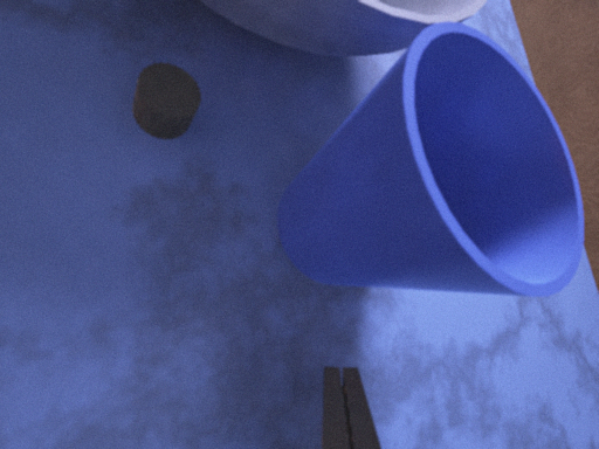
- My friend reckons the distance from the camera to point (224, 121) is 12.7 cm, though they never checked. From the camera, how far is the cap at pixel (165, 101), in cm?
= 11.4
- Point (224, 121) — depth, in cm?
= 14.2
